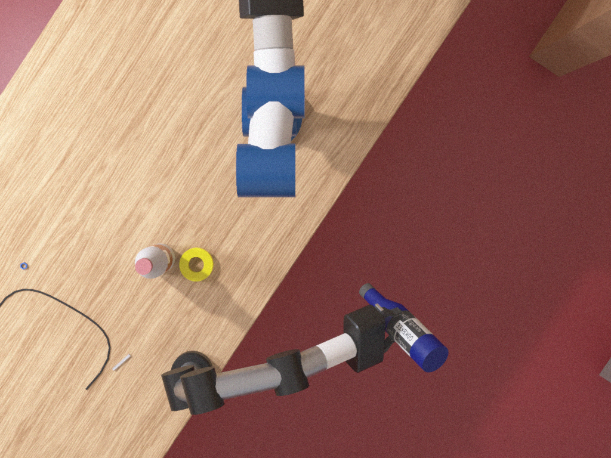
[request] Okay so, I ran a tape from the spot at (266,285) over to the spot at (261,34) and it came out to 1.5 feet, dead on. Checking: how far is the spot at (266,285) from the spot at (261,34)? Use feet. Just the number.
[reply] 1.5
